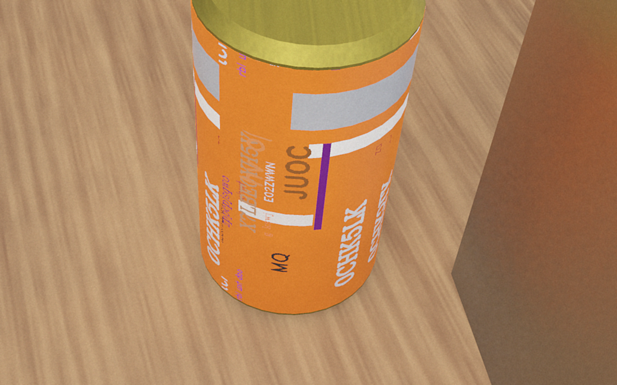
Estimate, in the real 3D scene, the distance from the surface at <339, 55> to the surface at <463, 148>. approx 162 mm
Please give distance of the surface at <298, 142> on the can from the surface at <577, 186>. I get 76 mm.
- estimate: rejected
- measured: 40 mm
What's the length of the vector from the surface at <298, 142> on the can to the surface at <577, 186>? It's 40 mm, as stated.
